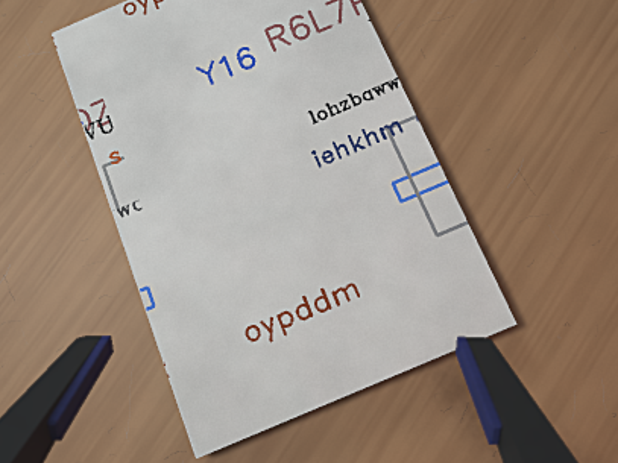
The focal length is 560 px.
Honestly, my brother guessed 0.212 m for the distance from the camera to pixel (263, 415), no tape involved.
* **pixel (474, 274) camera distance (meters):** 0.278
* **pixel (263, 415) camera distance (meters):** 0.278
